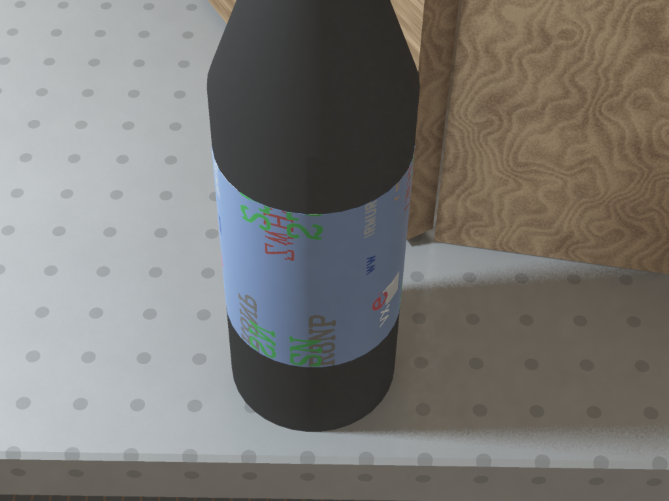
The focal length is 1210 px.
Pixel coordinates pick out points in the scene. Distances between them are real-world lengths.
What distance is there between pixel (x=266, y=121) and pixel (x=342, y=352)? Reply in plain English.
The direct distance between pixel (x=266, y=121) and pixel (x=342, y=352) works out to 102 mm.
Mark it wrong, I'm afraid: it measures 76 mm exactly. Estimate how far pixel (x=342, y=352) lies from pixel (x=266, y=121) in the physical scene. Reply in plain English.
From pixel (x=266, y=121) to pixel (x=342, y=352) it is 76 mm.
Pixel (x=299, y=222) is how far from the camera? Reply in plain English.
Pixel (x=299, y=222) sits 255 mm from the camera.
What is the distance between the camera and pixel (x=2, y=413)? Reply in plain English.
The distance between the lens and pixel (x=2, y=413) is 321 mm.
